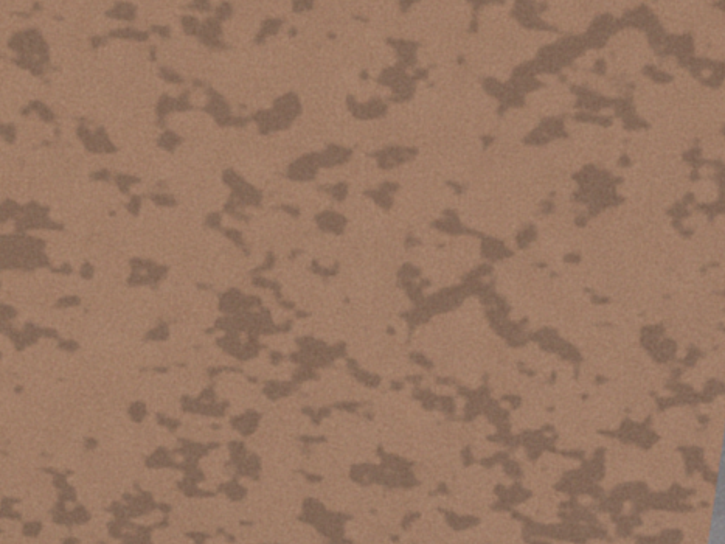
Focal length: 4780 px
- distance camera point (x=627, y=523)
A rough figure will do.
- 42cm
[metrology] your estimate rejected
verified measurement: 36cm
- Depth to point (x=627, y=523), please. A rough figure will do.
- 36cm
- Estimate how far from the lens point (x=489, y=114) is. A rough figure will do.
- 34cm
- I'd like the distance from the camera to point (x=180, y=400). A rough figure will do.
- 36cm
